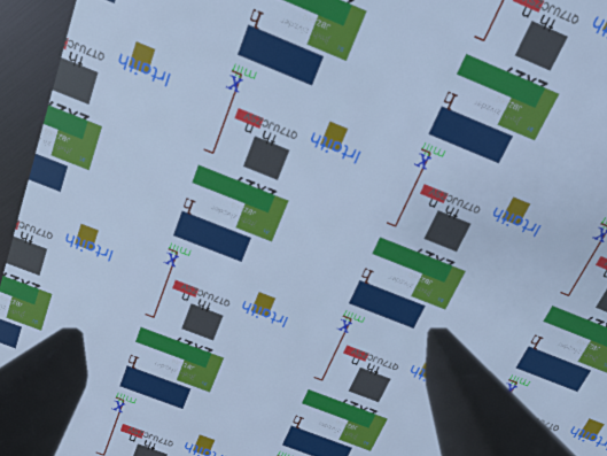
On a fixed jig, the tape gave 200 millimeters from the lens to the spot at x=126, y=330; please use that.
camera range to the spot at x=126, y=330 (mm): 200
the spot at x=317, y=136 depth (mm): 176
